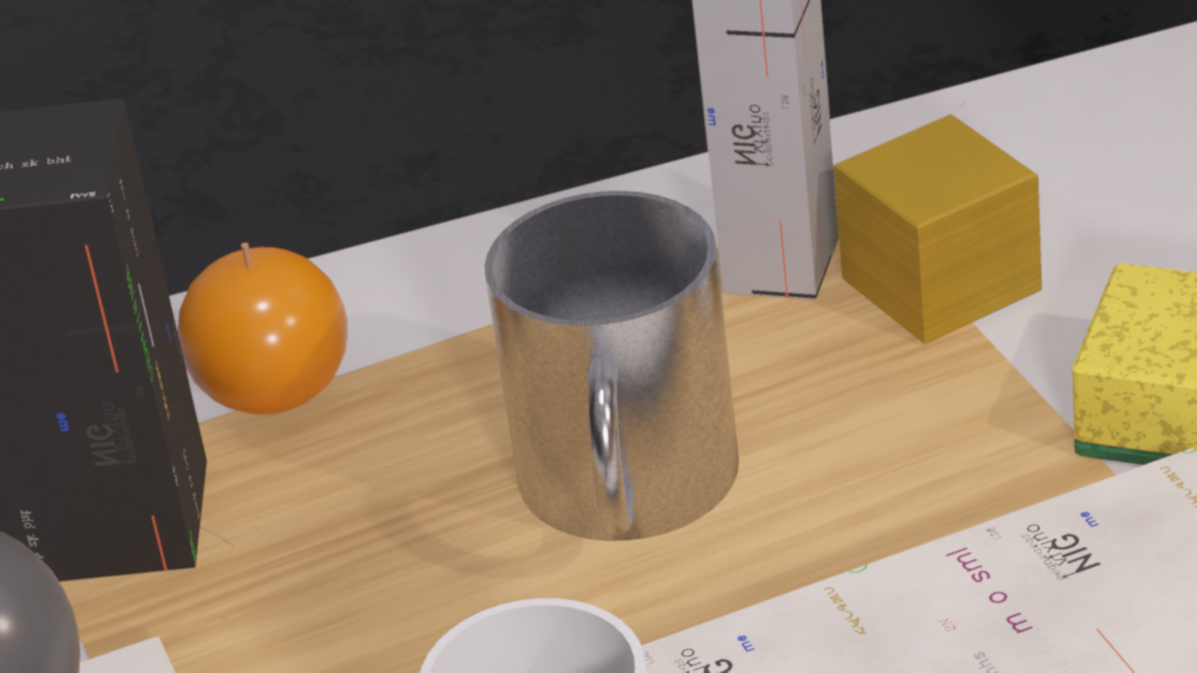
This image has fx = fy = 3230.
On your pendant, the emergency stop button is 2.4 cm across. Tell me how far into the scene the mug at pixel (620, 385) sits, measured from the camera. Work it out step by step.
True size ≈ 8.0 cm
Edge pixels: (502, 380), (726, 351)
Apparent size = √((726 − 502)² + (380 − 351)²) = 226 px
Distance = focal length × true size ÷ apparent size = 3230 × 8.0 ÷ 226 = 114.3 cm
